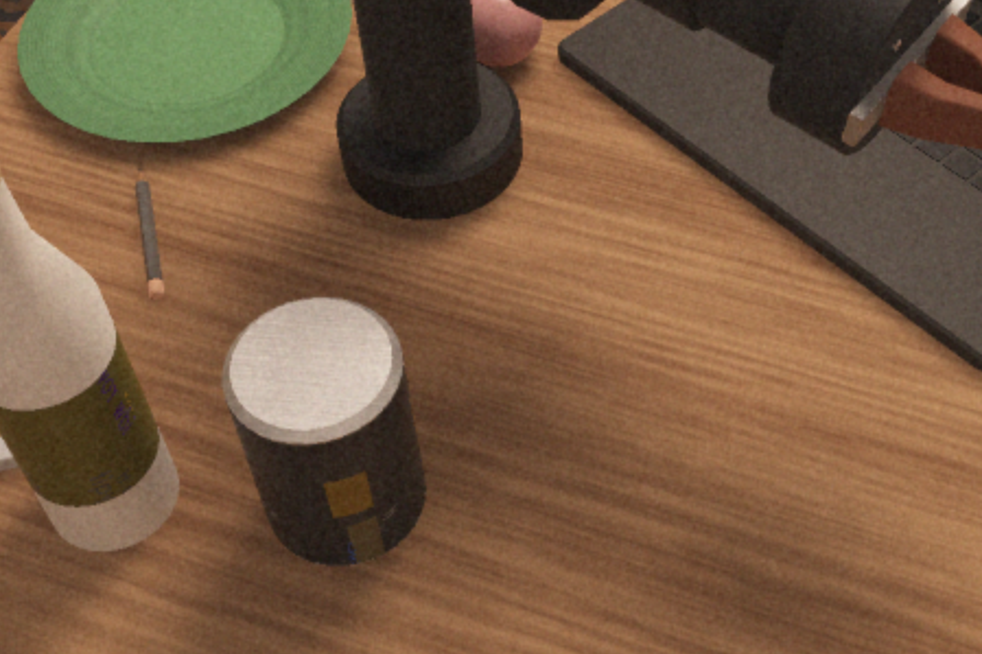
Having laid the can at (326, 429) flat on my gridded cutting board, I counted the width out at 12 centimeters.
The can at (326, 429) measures 12 centimeters across.
